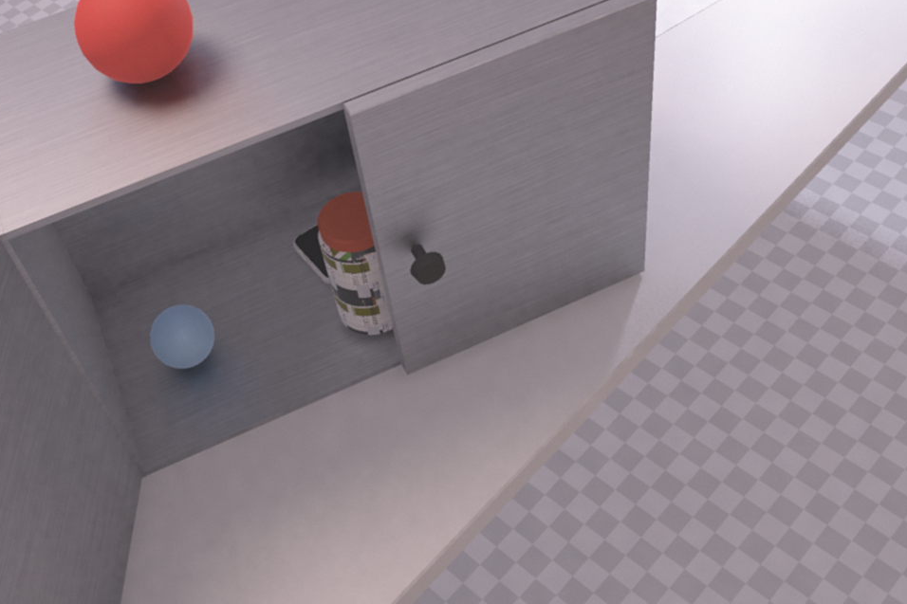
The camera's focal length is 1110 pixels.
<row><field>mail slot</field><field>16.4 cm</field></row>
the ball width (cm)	5.5
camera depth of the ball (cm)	96.6
